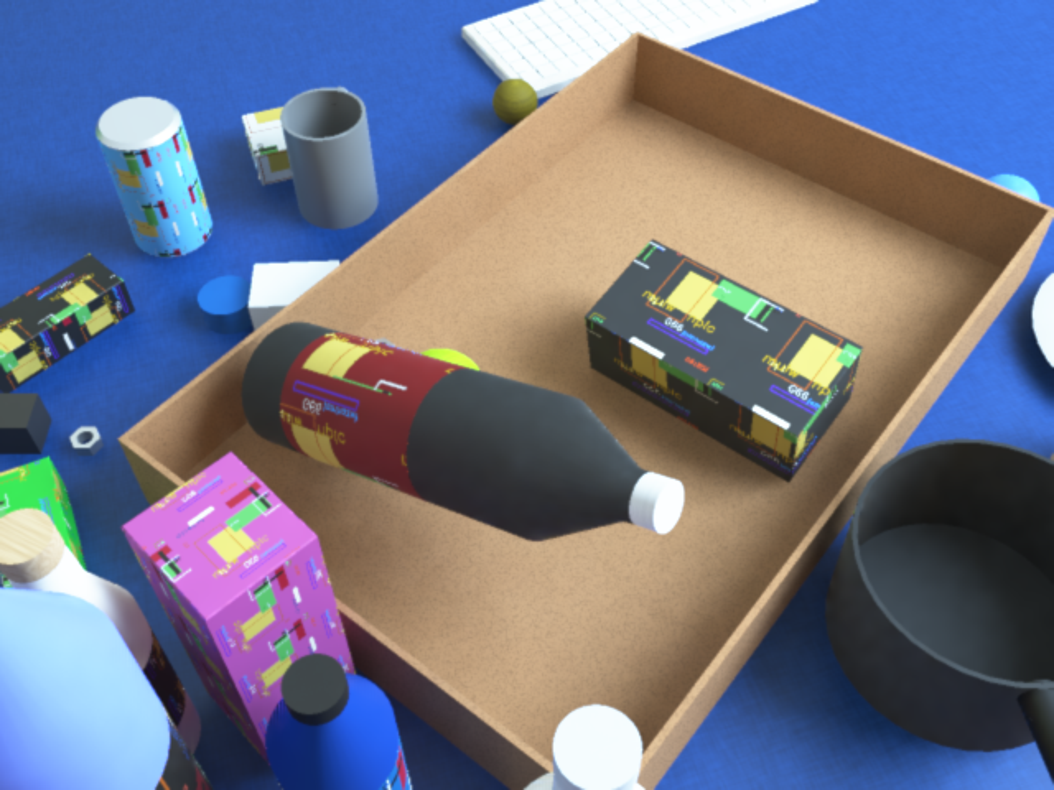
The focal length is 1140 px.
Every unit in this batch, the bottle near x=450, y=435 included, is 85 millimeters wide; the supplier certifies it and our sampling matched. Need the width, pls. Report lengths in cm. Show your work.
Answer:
Real size ≈ 8.5 cm, as given
There's nothing to calculate: the width is 8.5 cm.
